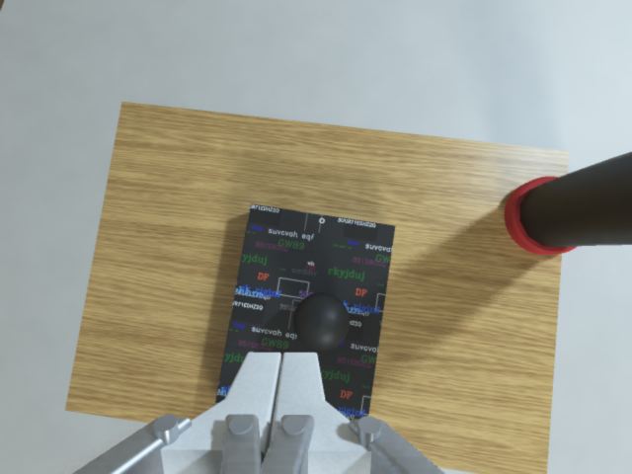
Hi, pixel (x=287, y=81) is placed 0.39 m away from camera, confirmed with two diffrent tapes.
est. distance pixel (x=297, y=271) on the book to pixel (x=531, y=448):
0.28 m
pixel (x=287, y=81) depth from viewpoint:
0.39 m
